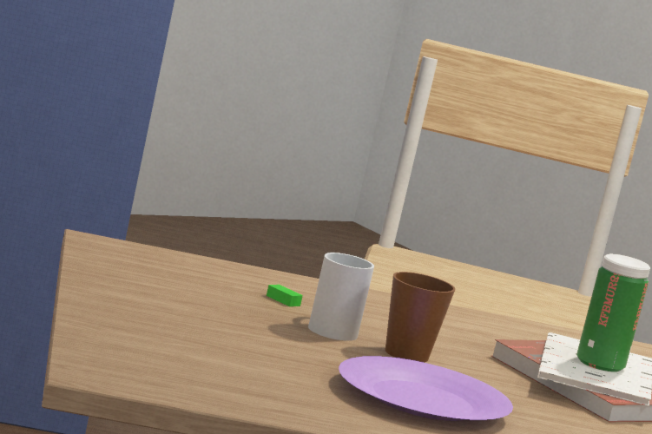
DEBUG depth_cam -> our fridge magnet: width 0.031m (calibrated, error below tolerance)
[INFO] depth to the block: 3.26m
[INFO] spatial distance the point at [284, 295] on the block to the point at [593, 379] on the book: 0.45m
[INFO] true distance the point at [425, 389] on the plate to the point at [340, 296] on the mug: 0.21m
